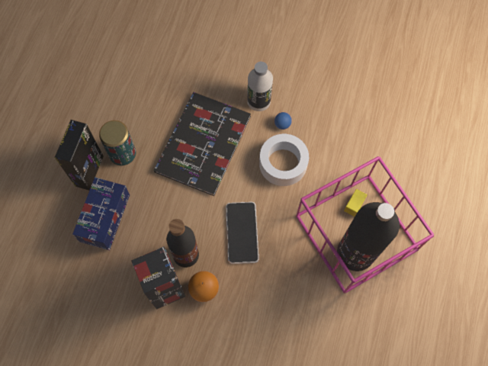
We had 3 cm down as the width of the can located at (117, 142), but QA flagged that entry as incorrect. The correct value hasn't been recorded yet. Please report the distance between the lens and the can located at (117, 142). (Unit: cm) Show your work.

Physical size ≈ 6.3 cm
Endpoints: (105, 149), (130, 136)
Apparent size = √((130 − 105)² + (149 − 136)²) = 28 px
Focal length ≈ 620 px
Depth = focal length × physical size ÷ apparent size = 620 × 6.3 ÷ 28 = 139.5 cm
